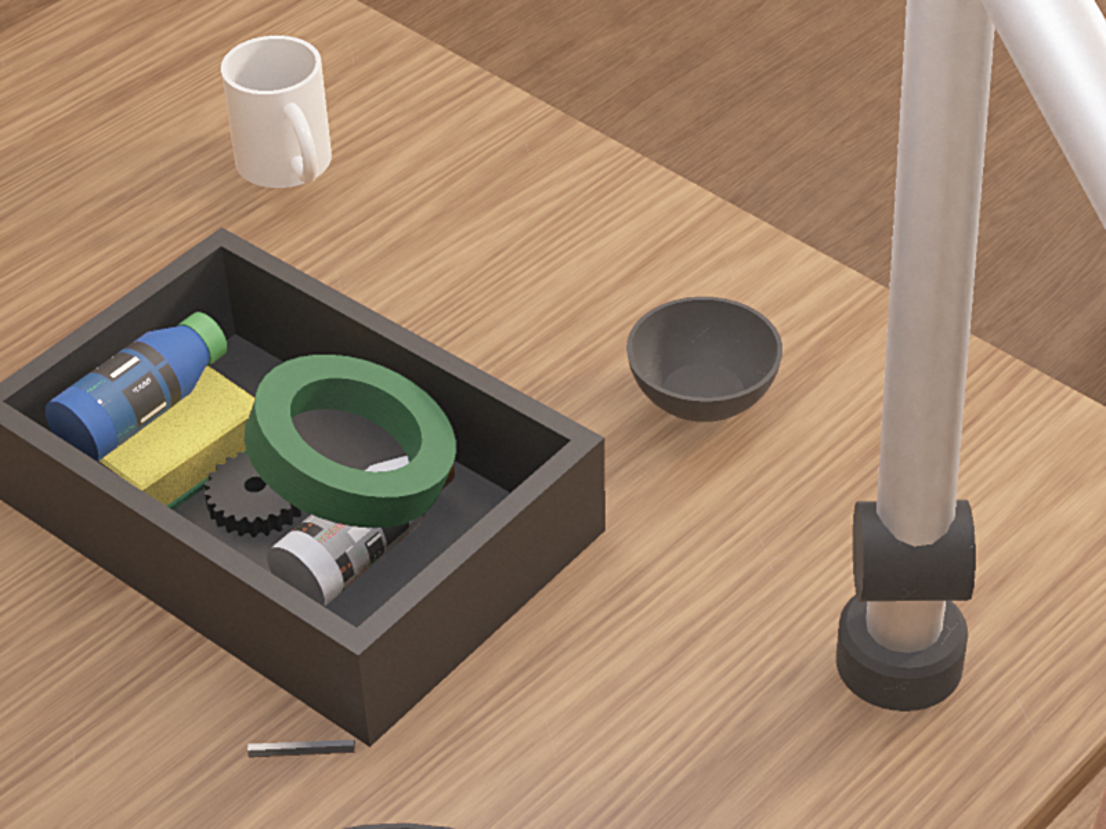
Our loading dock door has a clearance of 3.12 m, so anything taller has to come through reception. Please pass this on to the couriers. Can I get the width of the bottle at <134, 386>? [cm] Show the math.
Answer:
Distance from the camera ≈ 134.1 cm
Edge pixels: (117, 354), (161, 414)
Span in pixels = √((161 - 117)² + (414 - 354)²) = 74 px
Focal length ≈ 2340 px
Physical span = distance from the camera · span in pixels / focal length = 134.1 · 74 / 2340 = 4.2 cm
